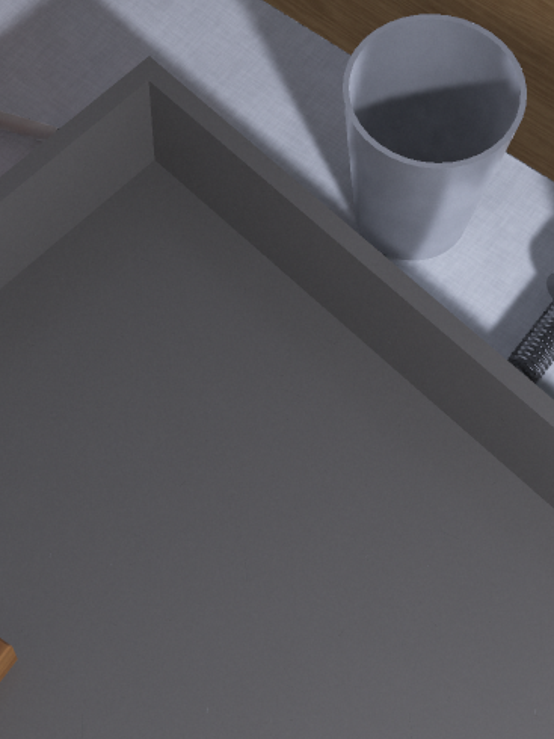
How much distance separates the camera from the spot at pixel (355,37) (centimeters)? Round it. 172 centimeters
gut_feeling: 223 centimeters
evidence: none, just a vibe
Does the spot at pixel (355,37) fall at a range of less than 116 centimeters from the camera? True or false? false
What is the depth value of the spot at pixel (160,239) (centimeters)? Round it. 88 centimeters
